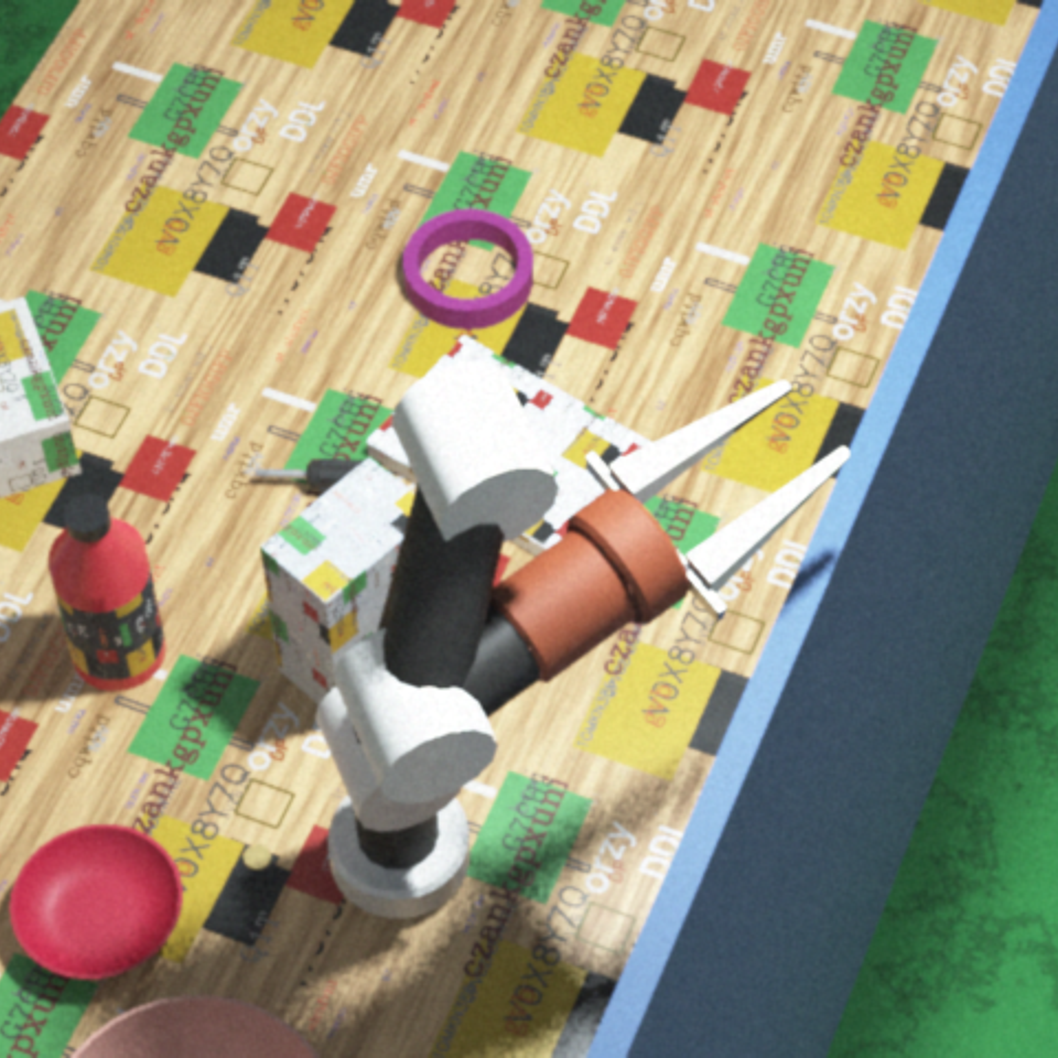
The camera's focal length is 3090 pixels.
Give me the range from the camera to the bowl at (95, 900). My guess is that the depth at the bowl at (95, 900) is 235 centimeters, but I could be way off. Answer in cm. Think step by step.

Actual size ≈ 11.1 cm
Edge pixels: (12, 901), (181, 901)
Apparent size = 181 - 12 = 169 px
Distance = focal length · actual size / apparent size = 3090 · 11.1 / 169 = 203.0 cm
